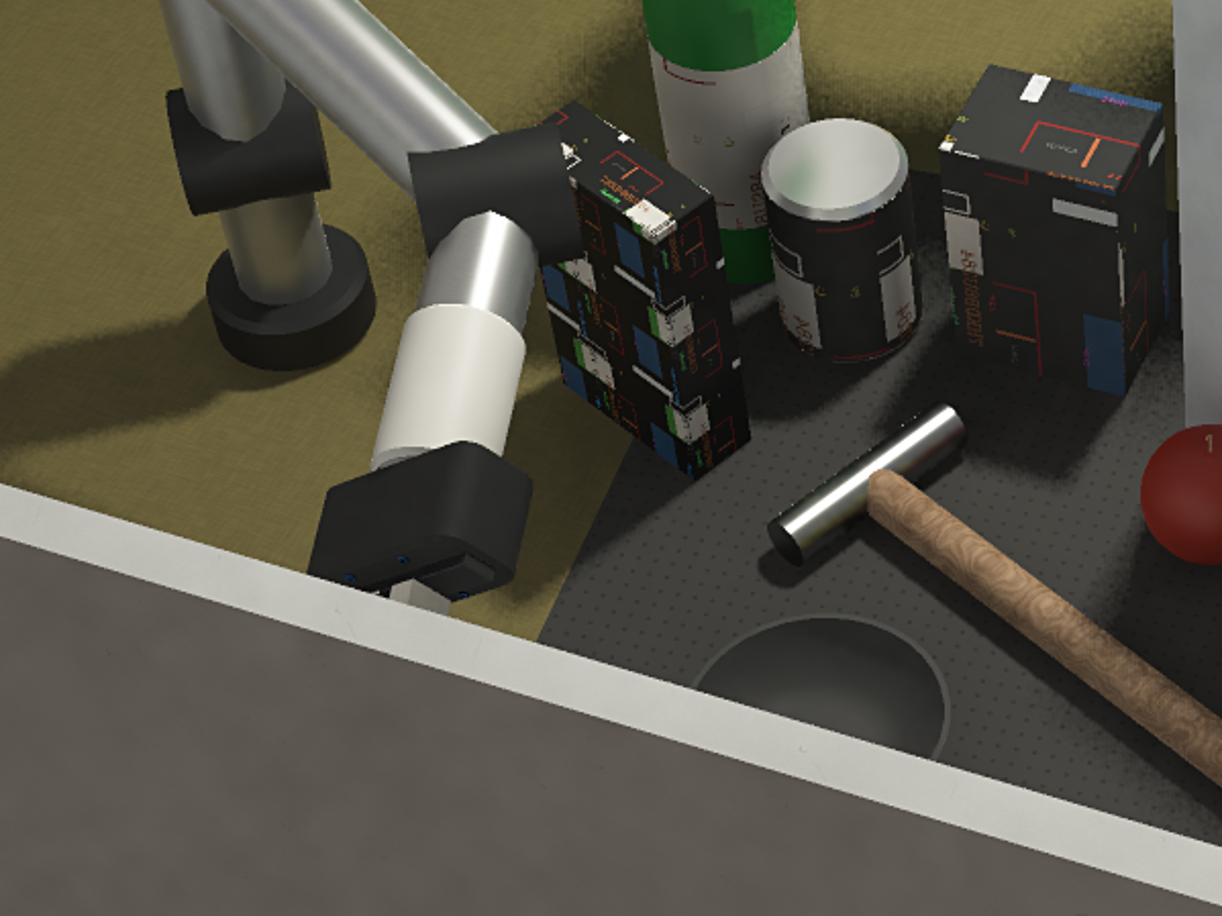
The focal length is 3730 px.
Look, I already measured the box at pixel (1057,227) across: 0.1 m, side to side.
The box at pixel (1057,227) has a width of 0.1 m.
